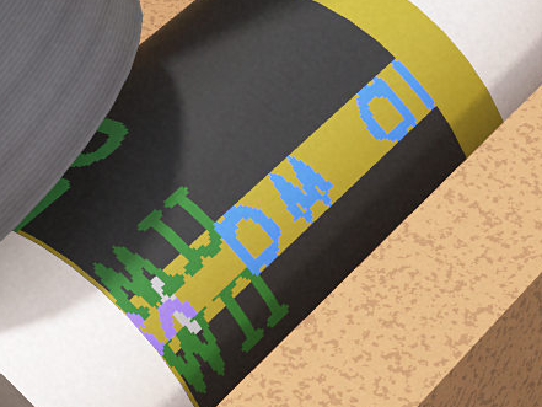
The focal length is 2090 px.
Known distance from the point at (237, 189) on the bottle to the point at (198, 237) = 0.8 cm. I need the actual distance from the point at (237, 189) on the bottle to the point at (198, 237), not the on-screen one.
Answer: 0.8 cm
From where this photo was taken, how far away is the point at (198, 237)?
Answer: ~22.3 cm
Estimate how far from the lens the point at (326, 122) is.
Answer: ~23.5 cm
